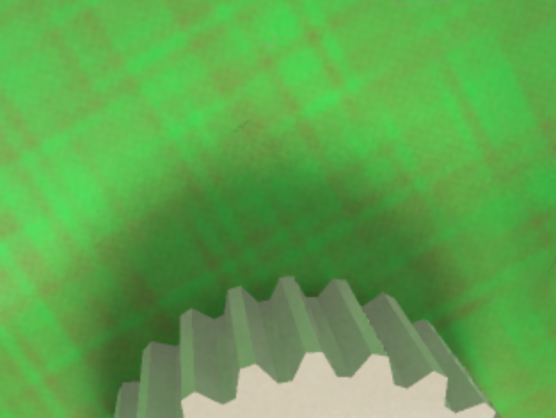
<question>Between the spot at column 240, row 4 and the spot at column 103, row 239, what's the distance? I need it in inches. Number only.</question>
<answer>1.5</answer>
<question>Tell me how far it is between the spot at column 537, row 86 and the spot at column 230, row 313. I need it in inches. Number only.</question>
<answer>2.1</answer>
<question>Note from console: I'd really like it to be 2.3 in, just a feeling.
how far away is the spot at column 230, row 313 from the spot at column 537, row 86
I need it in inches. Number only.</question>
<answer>2.1</answer>
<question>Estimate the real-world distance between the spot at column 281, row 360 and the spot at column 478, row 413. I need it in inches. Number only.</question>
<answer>1</answer>
